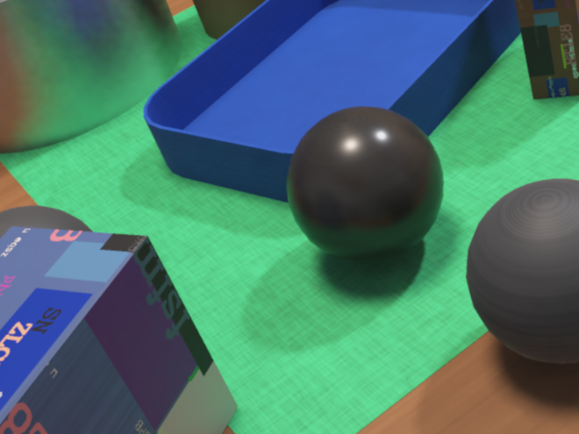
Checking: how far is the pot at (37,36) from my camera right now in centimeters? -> 56.7 cm.
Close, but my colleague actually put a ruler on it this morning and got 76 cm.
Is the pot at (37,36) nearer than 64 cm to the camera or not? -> No.
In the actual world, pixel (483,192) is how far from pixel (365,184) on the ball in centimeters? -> 11.4 cm.
